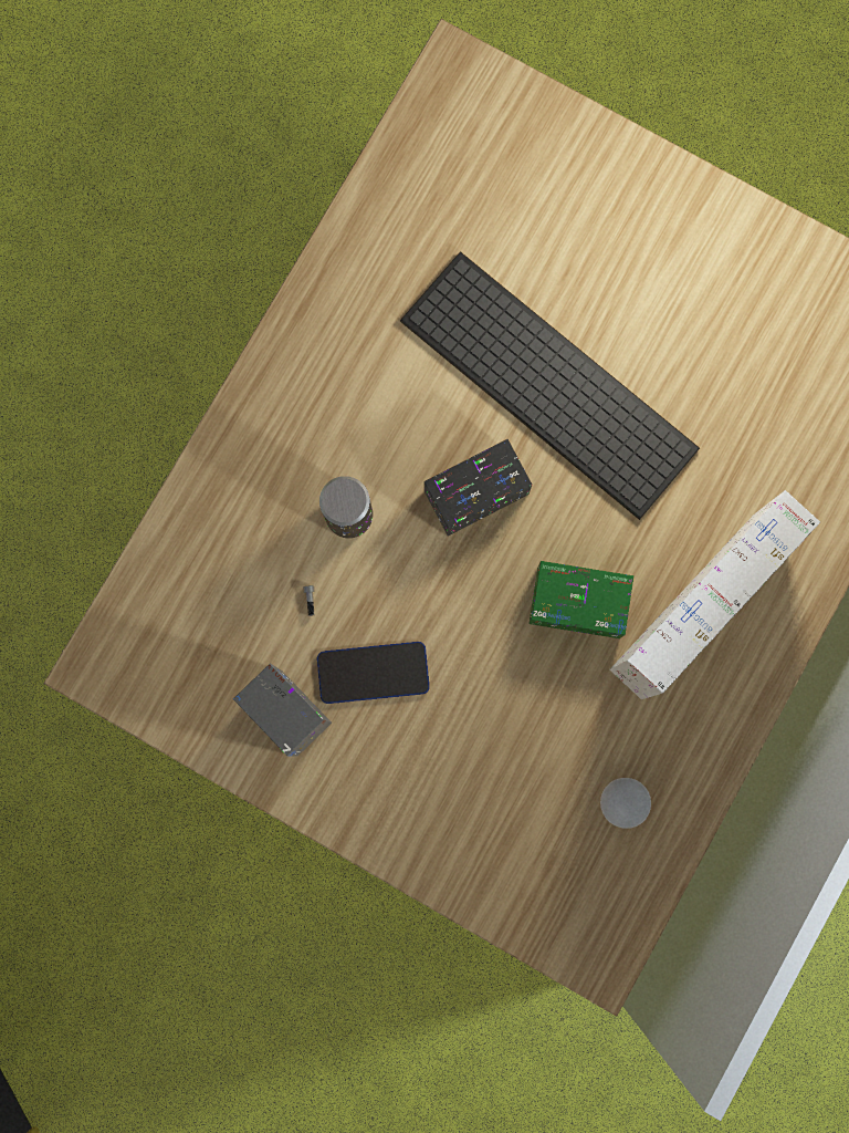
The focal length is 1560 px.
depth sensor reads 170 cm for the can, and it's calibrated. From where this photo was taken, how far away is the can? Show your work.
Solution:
Distance = 170.0 cm (from the question)
Answer: 170.0 cm
